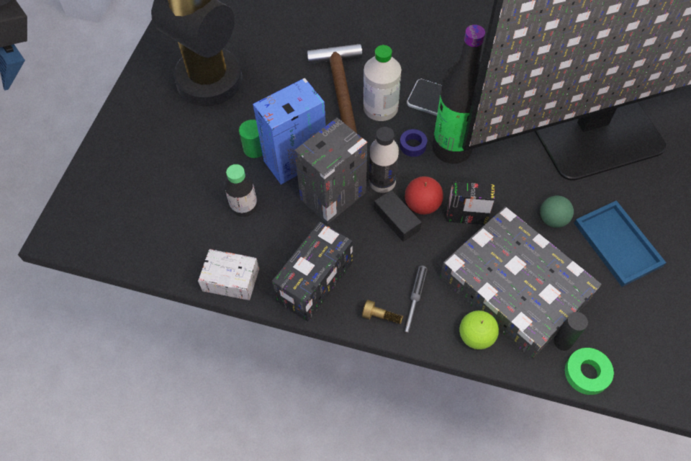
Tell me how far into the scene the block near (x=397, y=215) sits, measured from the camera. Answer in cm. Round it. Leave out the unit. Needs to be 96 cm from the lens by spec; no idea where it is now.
126
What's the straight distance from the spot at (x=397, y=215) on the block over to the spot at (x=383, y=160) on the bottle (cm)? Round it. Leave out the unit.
10
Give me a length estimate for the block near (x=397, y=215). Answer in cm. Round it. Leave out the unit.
9
